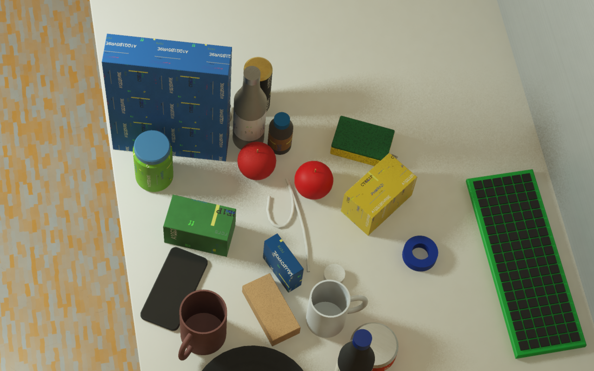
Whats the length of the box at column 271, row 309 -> close to 0.12m
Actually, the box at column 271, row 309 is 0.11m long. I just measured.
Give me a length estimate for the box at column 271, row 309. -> 0.11m end to end.
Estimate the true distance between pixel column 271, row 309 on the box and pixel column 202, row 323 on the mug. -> Straight line: 0.11m.
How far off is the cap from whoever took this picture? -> It's 2.21m away.
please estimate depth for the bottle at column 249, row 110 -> 2.2m.
